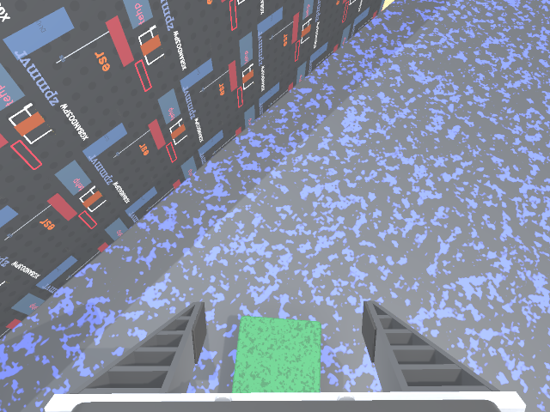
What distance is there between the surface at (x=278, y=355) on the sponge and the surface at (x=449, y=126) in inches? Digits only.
13.6
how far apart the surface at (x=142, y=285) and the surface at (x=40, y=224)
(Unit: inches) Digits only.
18.1
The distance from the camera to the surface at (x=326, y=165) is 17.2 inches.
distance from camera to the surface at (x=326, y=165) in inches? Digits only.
17.2
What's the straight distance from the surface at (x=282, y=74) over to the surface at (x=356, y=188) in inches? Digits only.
29.3
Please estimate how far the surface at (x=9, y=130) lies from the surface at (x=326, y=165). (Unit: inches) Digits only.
18.1
